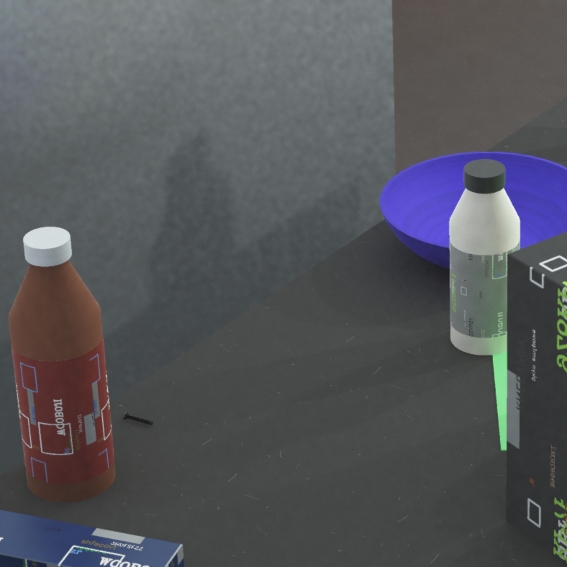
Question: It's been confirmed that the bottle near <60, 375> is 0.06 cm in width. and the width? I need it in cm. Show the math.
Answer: 0.06 cm can't be right, so I'll go by the picture.
Depth: about 157.5 cm
Edge pixels: (14, 369), (104, 359)
Span in the image = sqrt((104 - 14)^2 + (369 - 359)^2) = 91 px
Focal length: about 2390 px
Real span = depth * span in the image / focal length = 157.5 * 91 / 2390 = 6.0 cm
